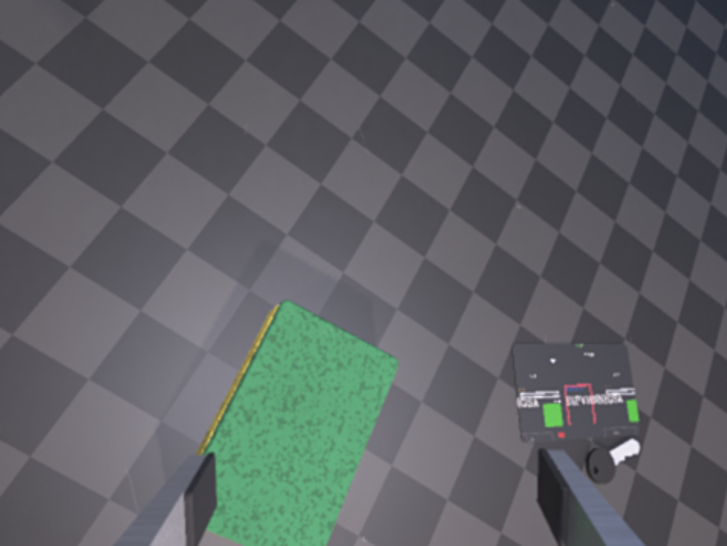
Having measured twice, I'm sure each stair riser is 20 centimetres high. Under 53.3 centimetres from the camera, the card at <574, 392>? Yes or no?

Yes.

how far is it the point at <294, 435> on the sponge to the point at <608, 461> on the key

Approx. 19.2 centimetres.

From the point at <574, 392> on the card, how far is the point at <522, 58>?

Approx. 22.1 centimetres.

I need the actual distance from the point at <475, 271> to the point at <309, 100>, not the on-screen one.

Approx. 13.4 centimetres.

